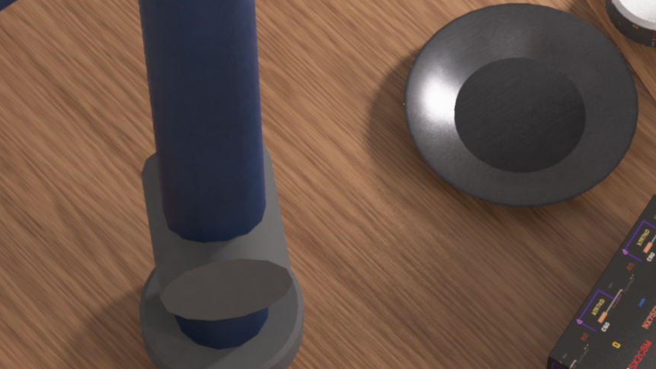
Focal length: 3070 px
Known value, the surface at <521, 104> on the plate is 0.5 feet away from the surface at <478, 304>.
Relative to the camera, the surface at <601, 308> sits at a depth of 6.4 feet.
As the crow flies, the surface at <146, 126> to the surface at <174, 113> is 1.2 feet.
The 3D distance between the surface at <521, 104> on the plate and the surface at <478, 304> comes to 0.5 feet.
